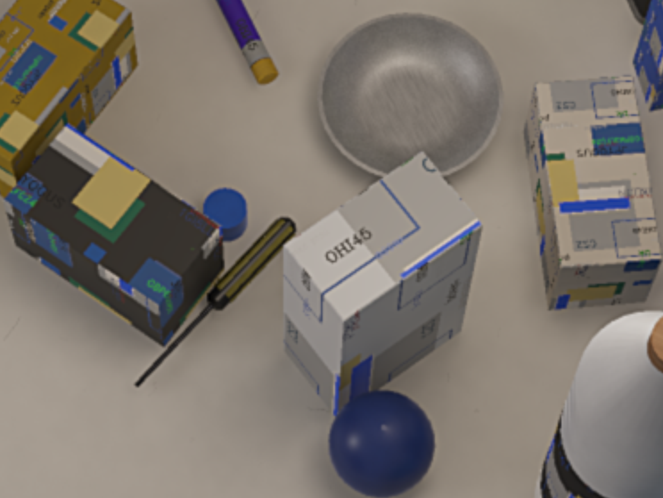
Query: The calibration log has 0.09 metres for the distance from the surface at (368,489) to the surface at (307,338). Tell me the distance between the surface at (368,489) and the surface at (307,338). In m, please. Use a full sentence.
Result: A string stretched from the surface at (368,489) to the surface at (307,338) would measure 0.09 metres.
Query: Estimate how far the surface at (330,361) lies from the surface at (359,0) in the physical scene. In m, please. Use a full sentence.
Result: The segment joining the surface at (359,0) and the surface at (330,361) has a length of 0.28 metres.
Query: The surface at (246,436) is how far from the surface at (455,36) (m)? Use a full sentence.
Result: Between the surface at (455,36) and the surface at (246,436), the distance is 0.28 metres.
